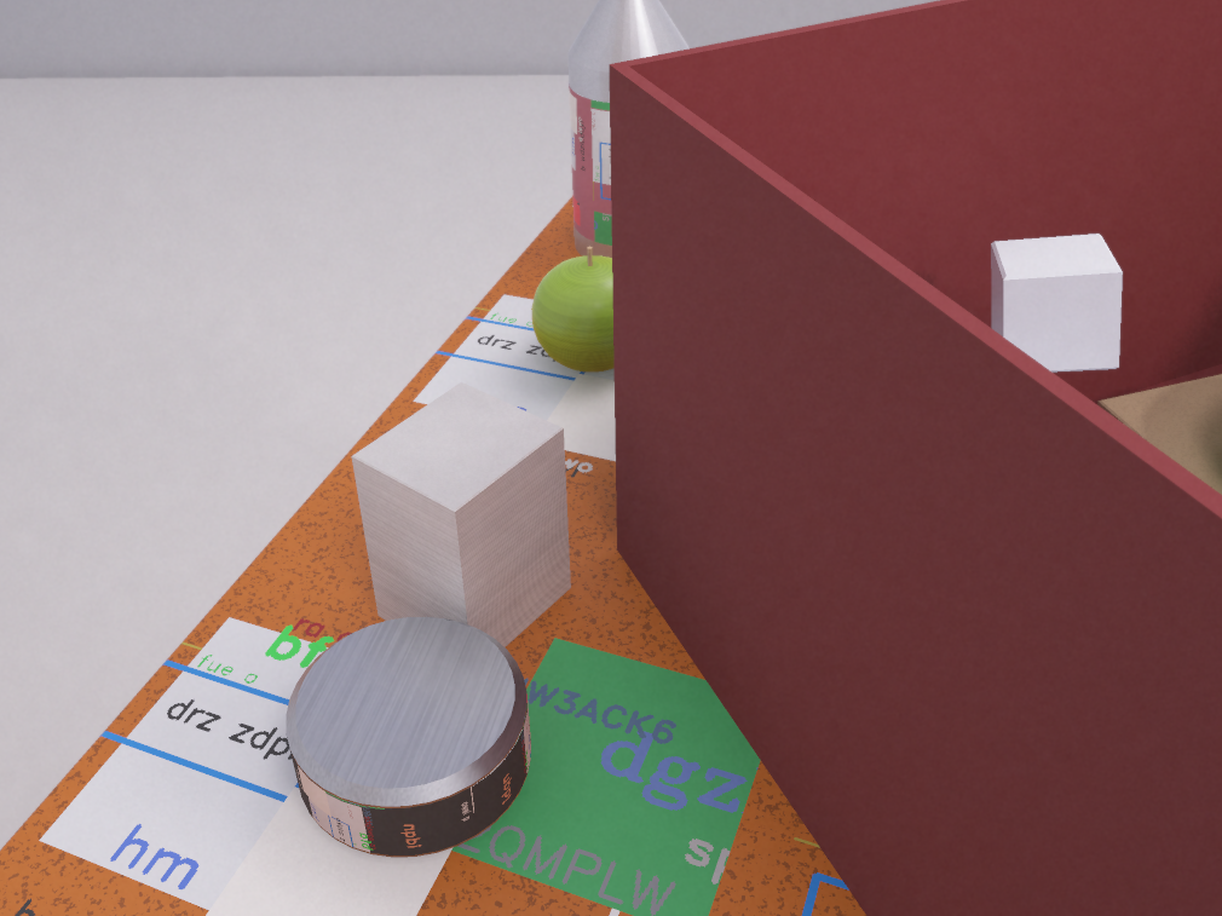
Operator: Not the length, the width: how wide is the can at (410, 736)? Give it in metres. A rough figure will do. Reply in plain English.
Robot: For the can at (410, 736), the width is 0.08 metres.
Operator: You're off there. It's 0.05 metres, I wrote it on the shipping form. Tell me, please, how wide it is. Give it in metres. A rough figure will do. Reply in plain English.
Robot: For the can at (410, 736), the width is 0.05 metres.
